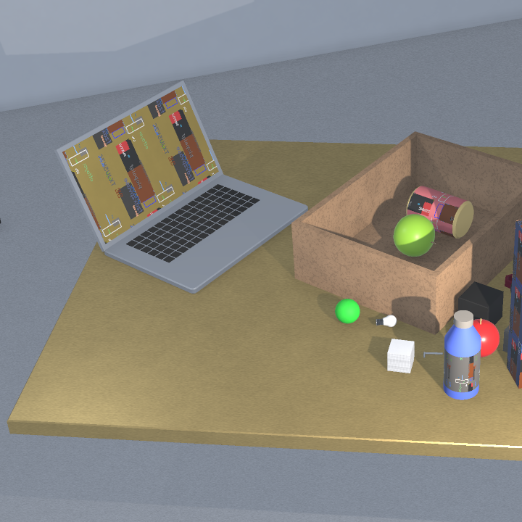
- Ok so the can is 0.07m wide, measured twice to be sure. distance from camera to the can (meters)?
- roughly 2.27m
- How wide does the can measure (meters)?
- 0.07m
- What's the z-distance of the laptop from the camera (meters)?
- roughly 2.4m
